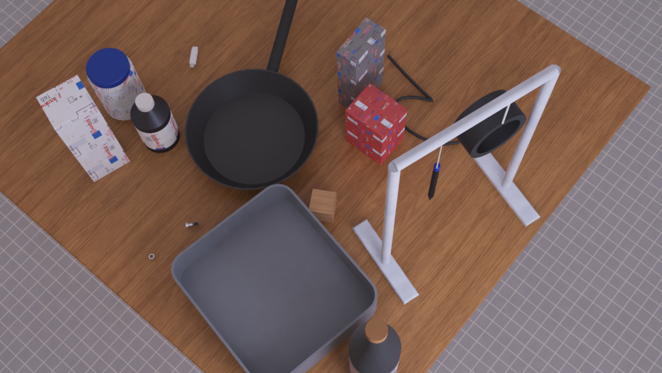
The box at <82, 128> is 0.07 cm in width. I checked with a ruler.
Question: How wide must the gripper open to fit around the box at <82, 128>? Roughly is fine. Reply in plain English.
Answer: About 0.07 m, going by the photo. Is 0.07 cm a typo?

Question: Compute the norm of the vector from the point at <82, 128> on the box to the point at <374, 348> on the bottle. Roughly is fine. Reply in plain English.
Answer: Close to 0.6 m.

